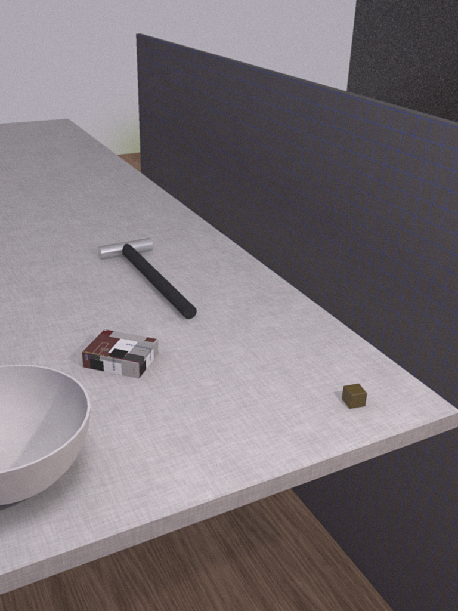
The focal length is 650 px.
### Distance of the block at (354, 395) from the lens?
around 88 centimetres

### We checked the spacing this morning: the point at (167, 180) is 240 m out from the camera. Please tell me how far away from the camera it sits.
That 240 m doesn't fit this picture. I'd estimate 245 centimetres.

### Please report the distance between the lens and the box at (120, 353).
around 95 centimetres

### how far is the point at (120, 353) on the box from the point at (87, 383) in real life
around 6 centimetres

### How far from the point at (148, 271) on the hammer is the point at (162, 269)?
around 7 centimetres

